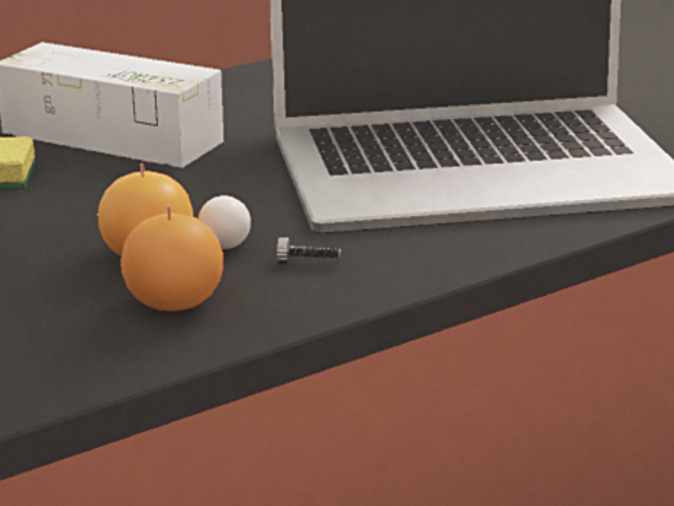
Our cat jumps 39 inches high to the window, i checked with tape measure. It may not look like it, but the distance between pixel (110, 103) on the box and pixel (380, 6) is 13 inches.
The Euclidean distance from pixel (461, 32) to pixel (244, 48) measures 149 inches.
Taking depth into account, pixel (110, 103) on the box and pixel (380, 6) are 13 inches apart.
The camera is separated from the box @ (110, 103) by 63 inches.
